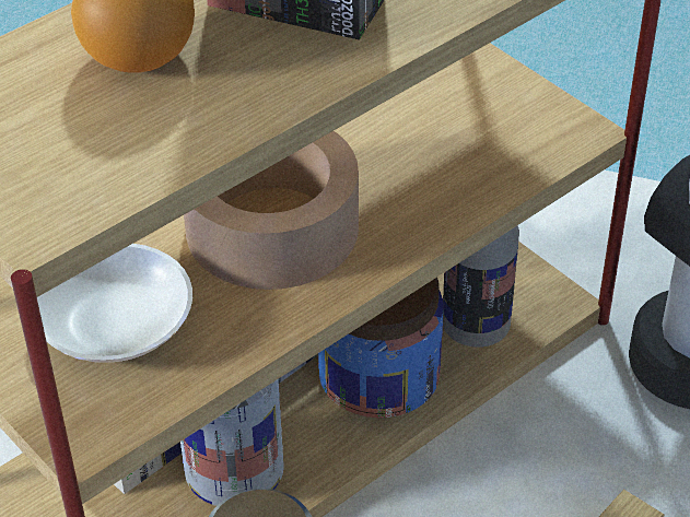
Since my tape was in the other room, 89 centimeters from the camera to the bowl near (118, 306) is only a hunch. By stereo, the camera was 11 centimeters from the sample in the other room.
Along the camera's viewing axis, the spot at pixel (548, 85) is 109.6 centimeters out.
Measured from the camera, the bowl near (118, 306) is 94.3 centimeters away.
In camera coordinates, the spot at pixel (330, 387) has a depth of 109.5 centimeters.
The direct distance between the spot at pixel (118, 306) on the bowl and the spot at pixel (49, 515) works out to 18.5 centimeters.
